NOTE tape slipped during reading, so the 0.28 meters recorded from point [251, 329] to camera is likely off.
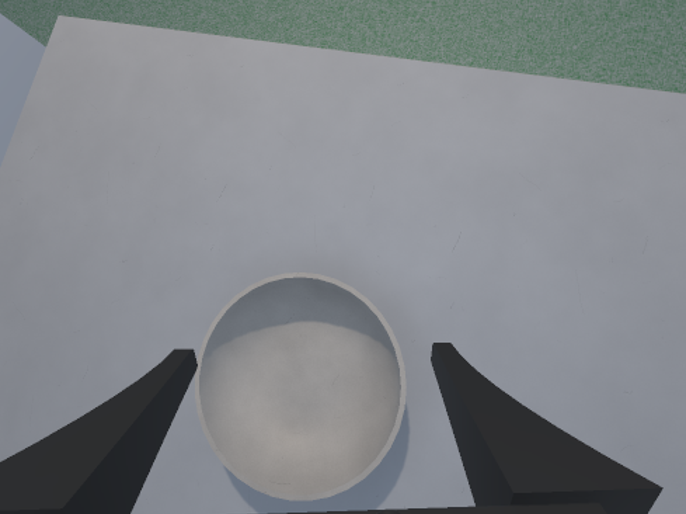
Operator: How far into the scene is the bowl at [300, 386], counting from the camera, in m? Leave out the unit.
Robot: 0.216
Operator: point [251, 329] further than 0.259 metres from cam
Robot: no
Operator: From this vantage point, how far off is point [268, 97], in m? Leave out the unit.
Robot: 0.253
